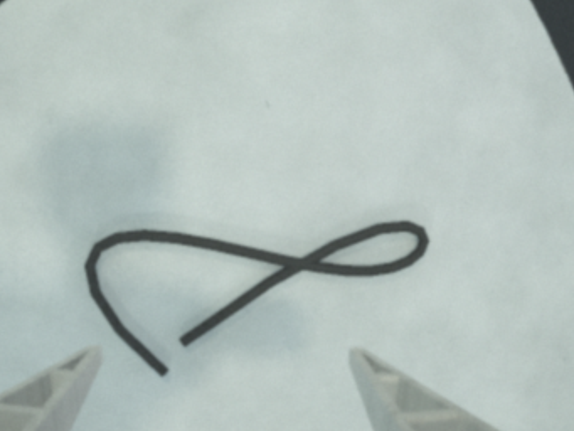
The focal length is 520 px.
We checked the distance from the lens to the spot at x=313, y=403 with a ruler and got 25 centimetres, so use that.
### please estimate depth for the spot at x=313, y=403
25 centimetres

